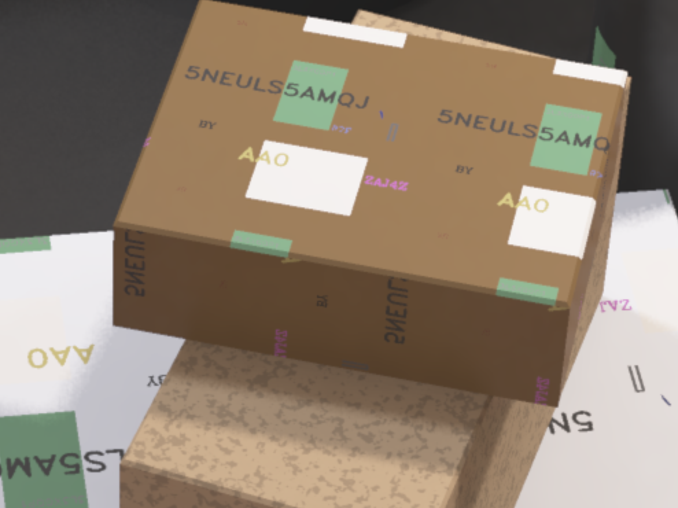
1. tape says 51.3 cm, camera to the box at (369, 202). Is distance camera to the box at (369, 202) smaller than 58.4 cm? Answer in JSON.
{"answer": true}
